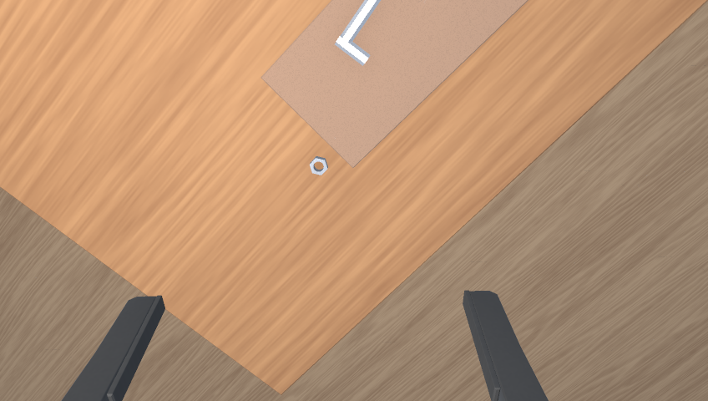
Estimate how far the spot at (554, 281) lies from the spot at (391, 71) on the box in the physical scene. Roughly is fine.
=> 109 cm
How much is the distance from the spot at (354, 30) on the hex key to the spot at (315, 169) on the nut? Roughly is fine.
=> 17 cm
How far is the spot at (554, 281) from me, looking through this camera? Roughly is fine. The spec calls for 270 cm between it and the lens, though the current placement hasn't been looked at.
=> 128 cm
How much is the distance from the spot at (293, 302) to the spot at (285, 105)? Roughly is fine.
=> 22 cm
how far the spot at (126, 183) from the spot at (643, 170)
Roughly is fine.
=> 116 cm
